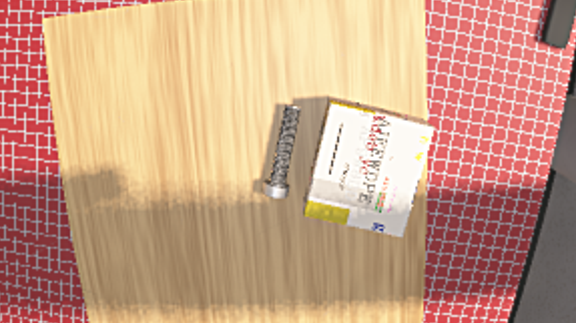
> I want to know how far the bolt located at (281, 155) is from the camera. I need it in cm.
About 33.2 centimeters
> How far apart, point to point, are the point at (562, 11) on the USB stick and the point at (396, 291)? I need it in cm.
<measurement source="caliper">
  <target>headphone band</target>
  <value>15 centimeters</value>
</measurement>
About 20.5 centimeters
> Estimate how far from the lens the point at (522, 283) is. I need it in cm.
About 107.8 centimeters
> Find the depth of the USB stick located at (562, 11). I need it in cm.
About 31 centimeters
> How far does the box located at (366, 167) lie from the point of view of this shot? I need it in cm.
About 31 centimeters
